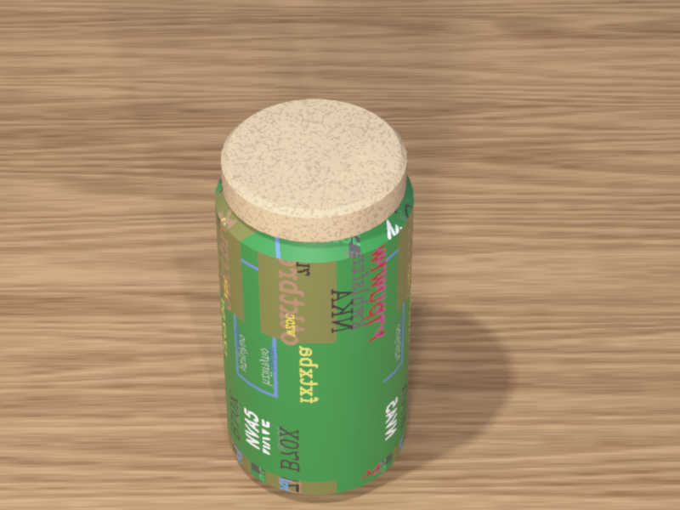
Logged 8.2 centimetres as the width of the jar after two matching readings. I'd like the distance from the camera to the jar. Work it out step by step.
Actual span: about 8.2 cm (given)
Edges: (220, 297), (410, 297)
Apparent span = 410 - 220 = 190 px
Focal length: about 1970 px
Depth = focal length * actual span / apparent span = 1970 * 8.2 / 190 = 85.0 cm
